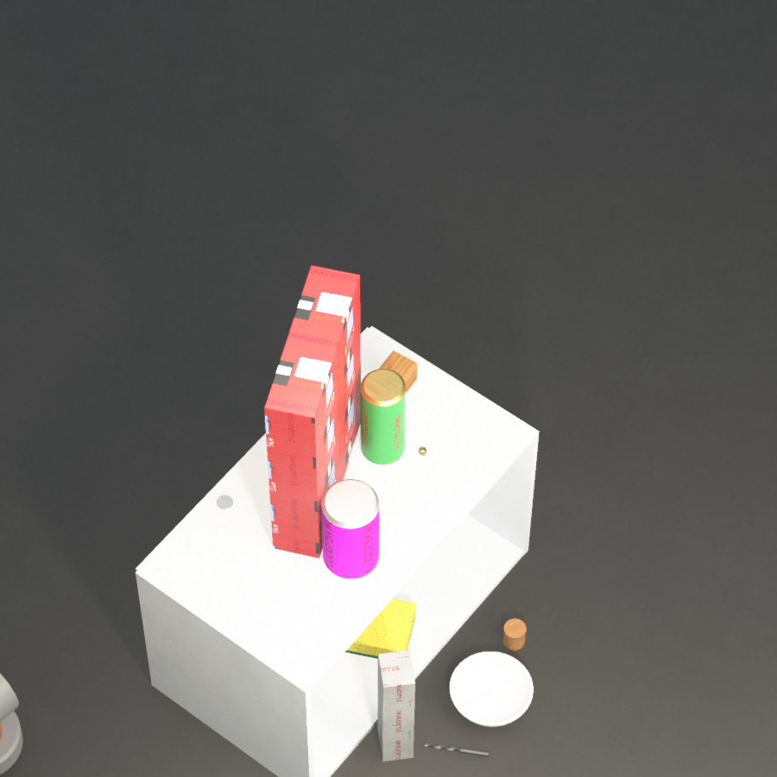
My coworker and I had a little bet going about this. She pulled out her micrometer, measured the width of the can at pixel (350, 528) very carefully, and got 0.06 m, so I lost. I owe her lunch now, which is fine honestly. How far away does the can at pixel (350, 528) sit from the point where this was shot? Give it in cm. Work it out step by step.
Actual span ≈ 6.0 cm (your figure)
Edge pixels: (322, 529), (379, 529)
Span in pixels = 379 − 322 = 57 px
Focal length ≈ 2680 px
Distance = focal length × actual span / span in pixels = 2680 × 6.0 / 57 = 282.1 cm
